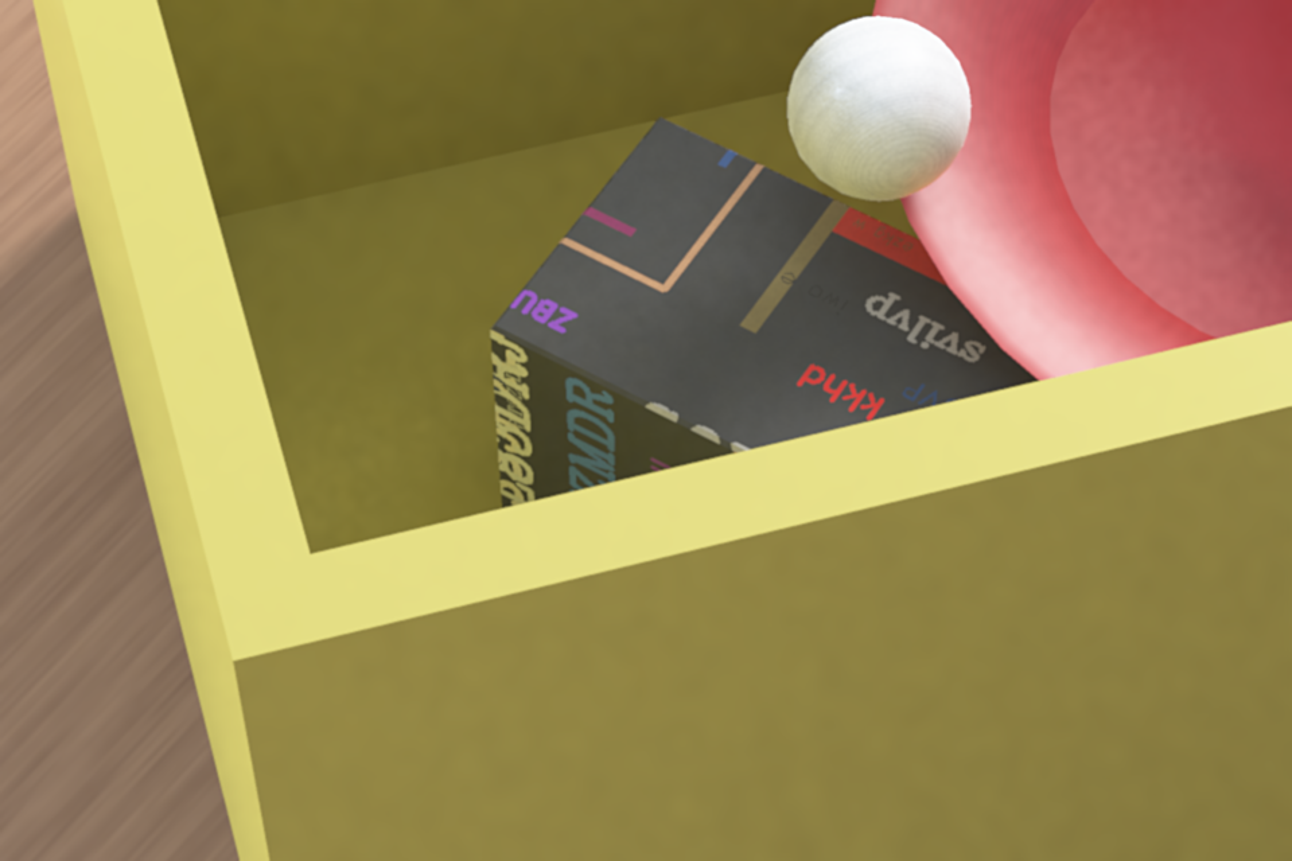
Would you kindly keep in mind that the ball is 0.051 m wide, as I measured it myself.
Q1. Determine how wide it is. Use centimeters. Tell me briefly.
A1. 5.1cm

